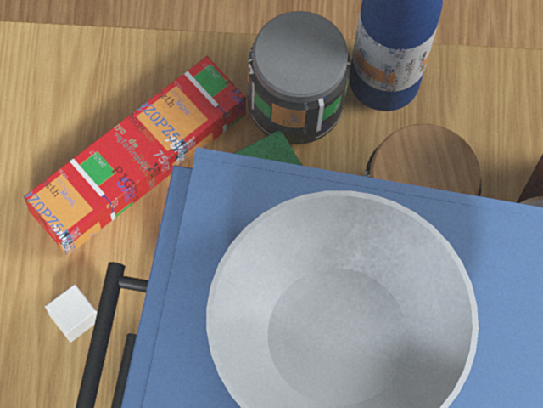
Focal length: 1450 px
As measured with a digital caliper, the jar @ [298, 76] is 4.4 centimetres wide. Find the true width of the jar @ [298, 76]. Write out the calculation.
Actual size ≈ 4.4 cm (from the question)
Answer: 4.4 cm
